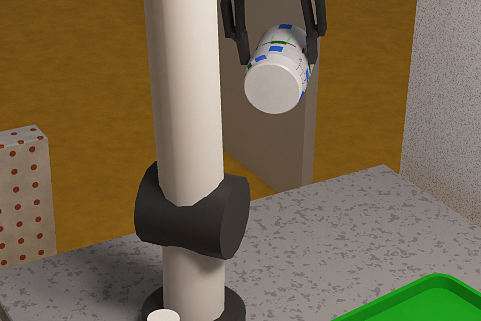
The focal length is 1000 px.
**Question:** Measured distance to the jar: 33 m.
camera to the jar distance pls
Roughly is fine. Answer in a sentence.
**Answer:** That 33 m doesn't fit this picture. I'd estimate 1.3 m.

